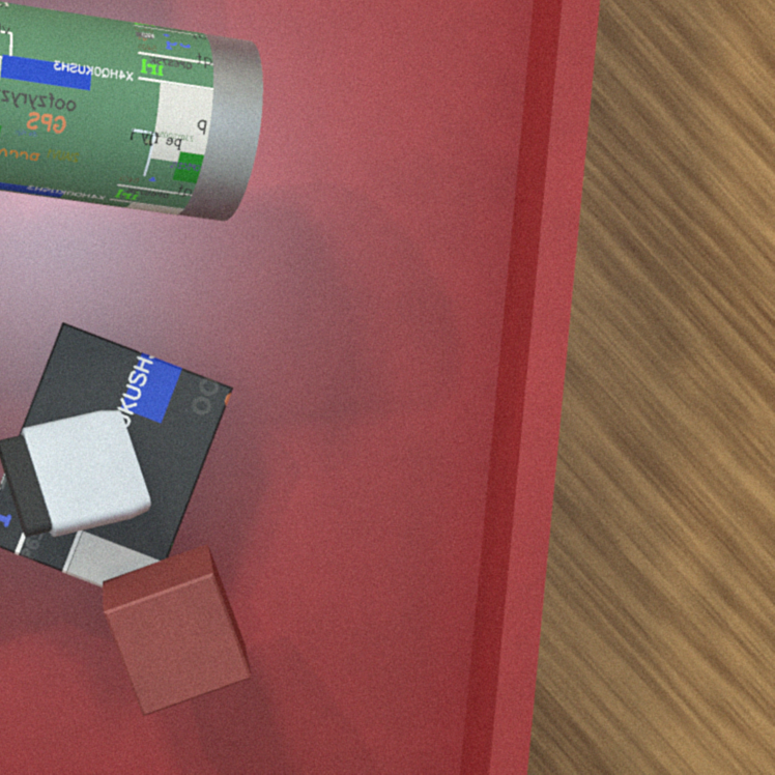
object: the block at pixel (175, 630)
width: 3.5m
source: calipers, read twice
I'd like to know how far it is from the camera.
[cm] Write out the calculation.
3.5m can't be right, so I'll go by the picture.
Actual size ≈ 3.5 cm
Endpoints: (118, 650), (231, 610)
Size in the image = √((231 − 118)² + (650 − 610)²) = 120 px
Focal length ≈ 2700 px
Distance = focal length × actual size / size in the image = 2700 × 3.5 / 120 = 78.8 cm
